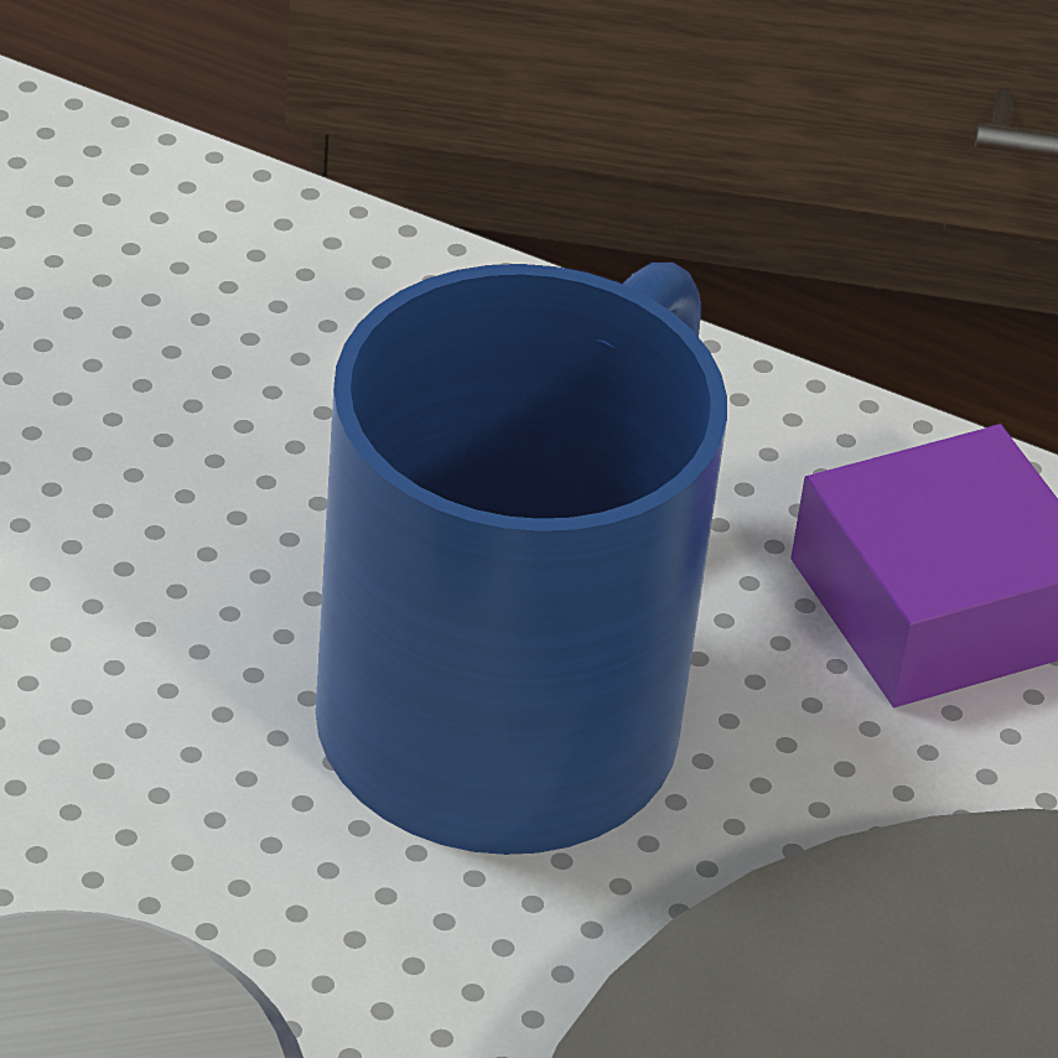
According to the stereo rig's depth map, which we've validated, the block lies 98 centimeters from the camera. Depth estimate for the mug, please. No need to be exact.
89 centimeters
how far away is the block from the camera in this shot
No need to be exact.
98 centimeters
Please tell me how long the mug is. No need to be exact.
14 centimeters
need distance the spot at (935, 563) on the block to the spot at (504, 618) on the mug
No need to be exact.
14 centimeters
